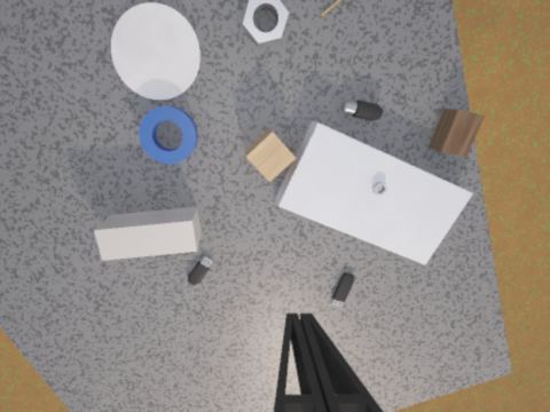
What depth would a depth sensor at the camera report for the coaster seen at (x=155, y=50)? 11.8 inches.
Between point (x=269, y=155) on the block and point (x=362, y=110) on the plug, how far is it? 4.3 inches.
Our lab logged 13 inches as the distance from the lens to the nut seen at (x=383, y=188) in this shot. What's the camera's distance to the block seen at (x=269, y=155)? 11.8 inches.
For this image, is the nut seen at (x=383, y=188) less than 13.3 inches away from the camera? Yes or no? Yes.
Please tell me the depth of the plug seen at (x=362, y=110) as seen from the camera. 12.4 inches.
